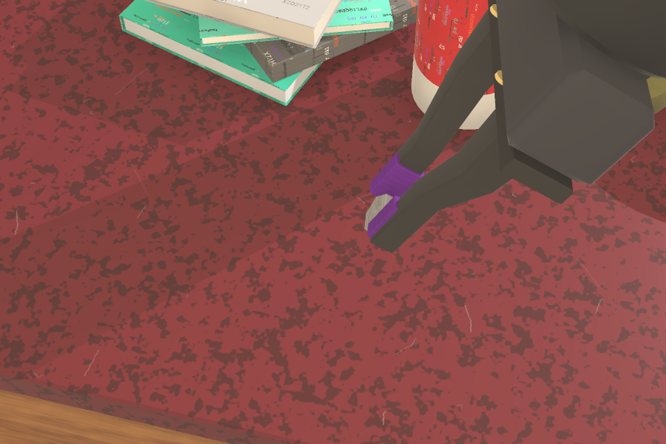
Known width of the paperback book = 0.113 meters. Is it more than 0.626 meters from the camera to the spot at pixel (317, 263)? yes
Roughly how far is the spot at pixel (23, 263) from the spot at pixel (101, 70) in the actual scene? 0.193 meters
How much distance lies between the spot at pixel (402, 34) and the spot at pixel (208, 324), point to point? 0.318 meters
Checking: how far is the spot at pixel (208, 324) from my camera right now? 0.754 meters
